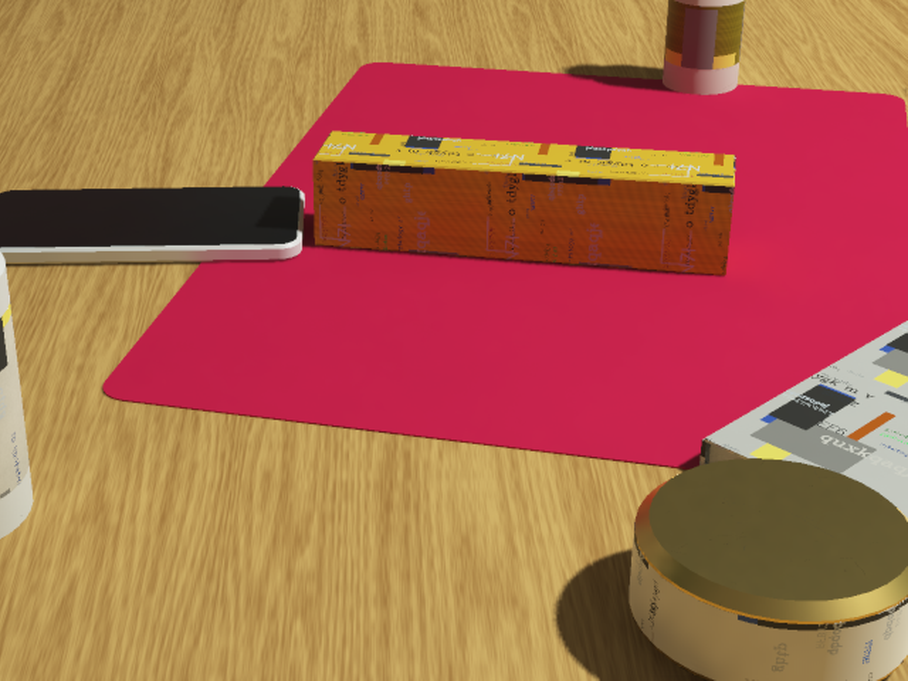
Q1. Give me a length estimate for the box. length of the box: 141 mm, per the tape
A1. 141 mm

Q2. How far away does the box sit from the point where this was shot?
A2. 563 mm

